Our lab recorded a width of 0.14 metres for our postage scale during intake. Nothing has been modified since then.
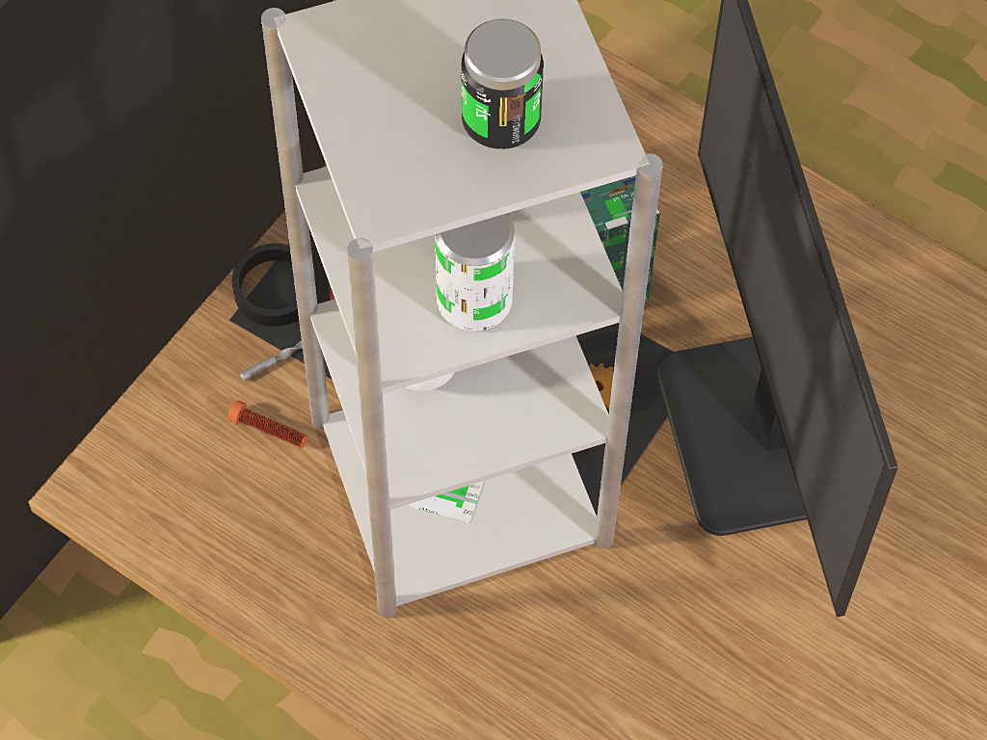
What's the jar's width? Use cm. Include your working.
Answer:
Depth ≈ 186.8 cm
Opposite edges: (462, 84), (542, 84)
Size in the image = 542 − 462 = 80 px
Focal length ≈ 2460 px
True size = depth × size in the image / focal length = 186.8 × 80 / 2460 = 6.1 cm
